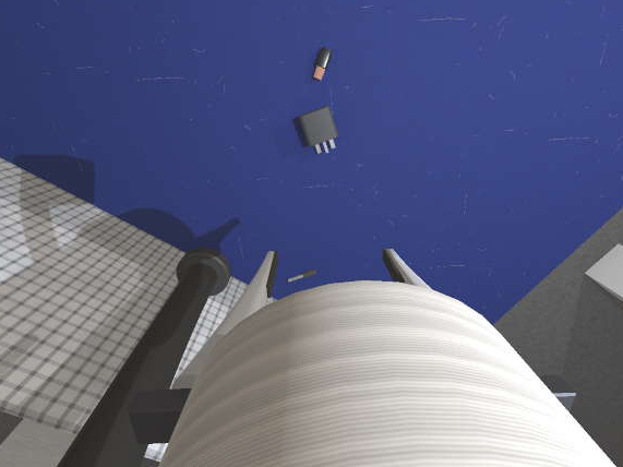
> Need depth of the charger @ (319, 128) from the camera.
0.409 m
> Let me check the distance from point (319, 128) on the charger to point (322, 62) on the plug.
0.085 m
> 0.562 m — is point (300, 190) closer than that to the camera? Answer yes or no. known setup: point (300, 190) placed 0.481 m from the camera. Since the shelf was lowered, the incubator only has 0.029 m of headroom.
Yes
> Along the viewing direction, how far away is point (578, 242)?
0.527 m
